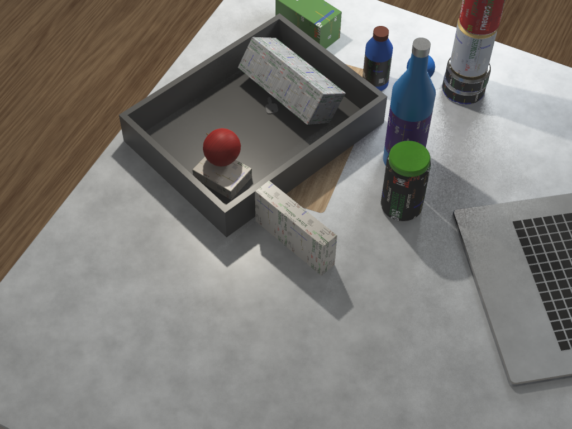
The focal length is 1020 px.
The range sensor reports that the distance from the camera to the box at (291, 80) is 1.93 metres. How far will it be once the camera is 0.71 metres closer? 1.22 metres
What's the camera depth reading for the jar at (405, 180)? Around 1.74 metres
